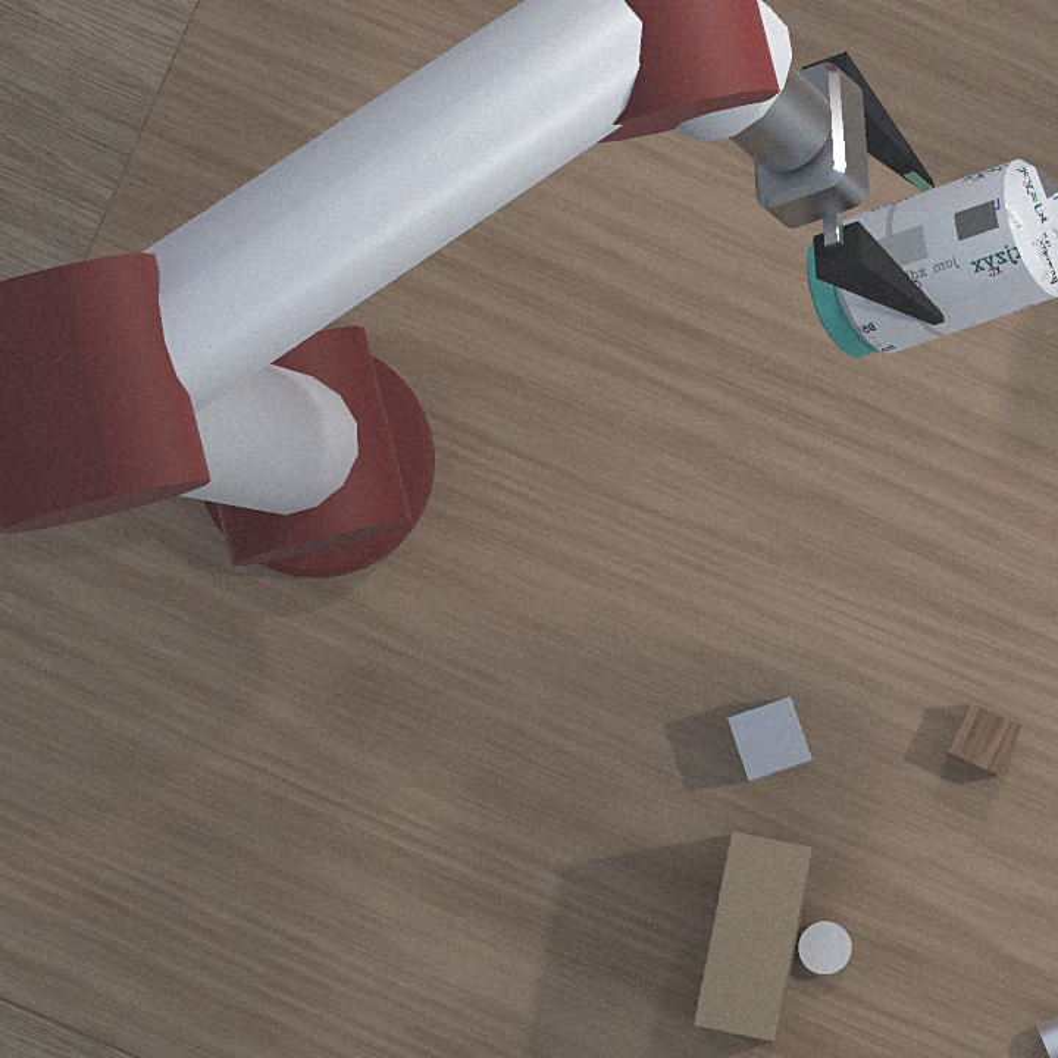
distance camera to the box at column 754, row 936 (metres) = 4.28
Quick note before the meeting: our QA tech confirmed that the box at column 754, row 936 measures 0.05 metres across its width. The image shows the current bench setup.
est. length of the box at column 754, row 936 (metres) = 0.12
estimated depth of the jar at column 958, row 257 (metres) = 4.4
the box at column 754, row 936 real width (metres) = 0.05
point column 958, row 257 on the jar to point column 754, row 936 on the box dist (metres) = 0.51
